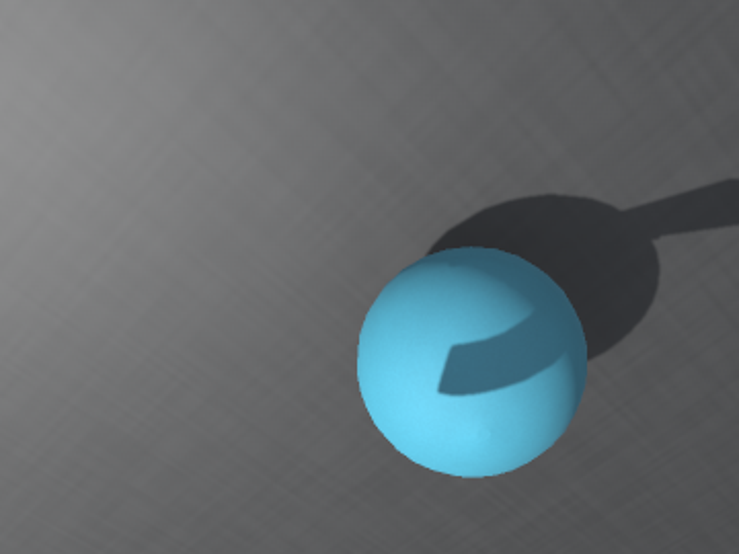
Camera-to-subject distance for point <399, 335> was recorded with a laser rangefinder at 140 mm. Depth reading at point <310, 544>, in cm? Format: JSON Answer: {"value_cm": 22.6}
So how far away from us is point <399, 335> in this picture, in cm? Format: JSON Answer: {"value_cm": 14}
